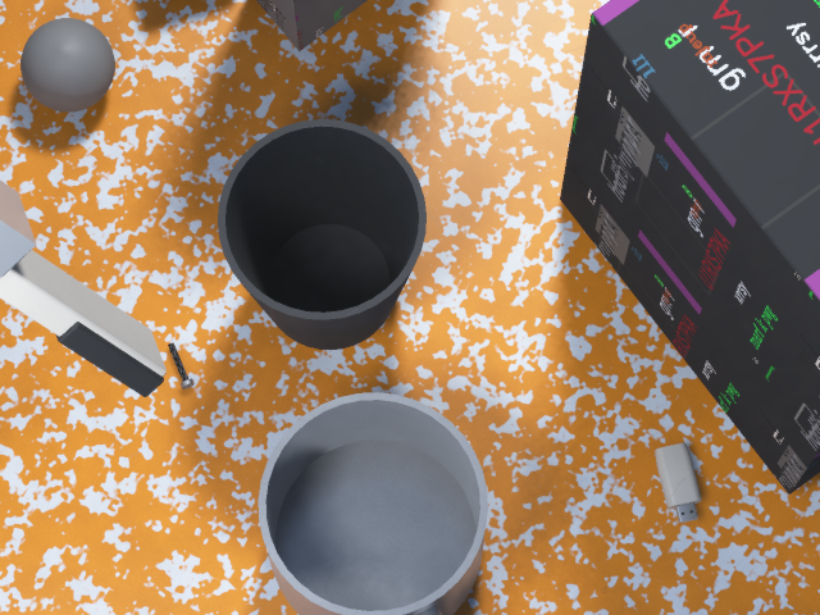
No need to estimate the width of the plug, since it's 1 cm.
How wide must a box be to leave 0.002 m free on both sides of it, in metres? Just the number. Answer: 0.014
